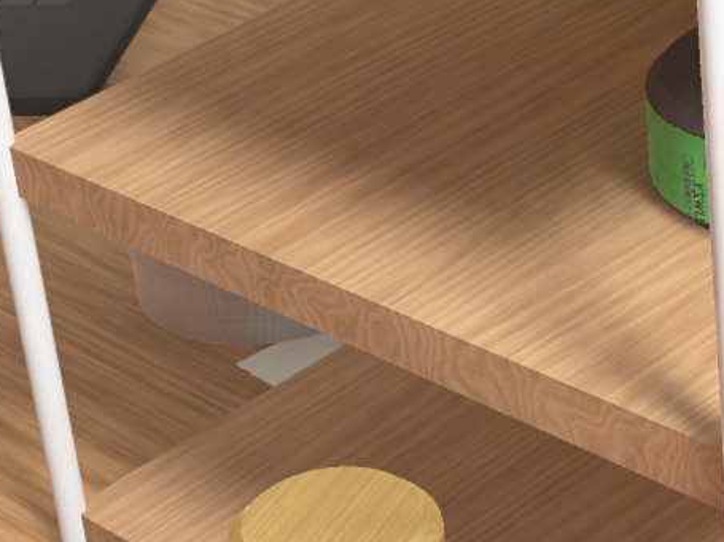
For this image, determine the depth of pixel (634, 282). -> 69cm
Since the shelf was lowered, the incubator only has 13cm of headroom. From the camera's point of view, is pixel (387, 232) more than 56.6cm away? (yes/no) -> Yes
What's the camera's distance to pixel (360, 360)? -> 93.3cm
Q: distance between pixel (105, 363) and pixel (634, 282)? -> 33.9cm
